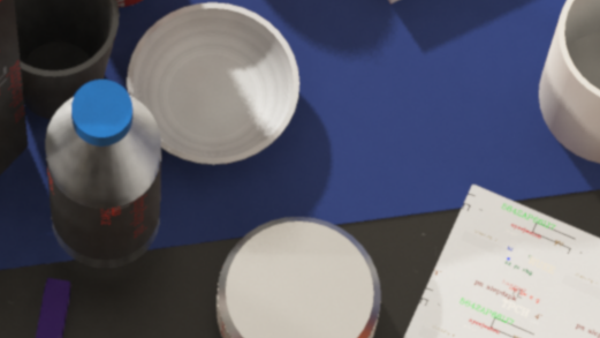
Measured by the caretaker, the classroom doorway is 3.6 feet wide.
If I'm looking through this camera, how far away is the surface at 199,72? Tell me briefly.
5.8 feet.

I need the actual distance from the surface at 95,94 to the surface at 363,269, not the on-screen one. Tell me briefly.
Estimated: 0.6 feet.

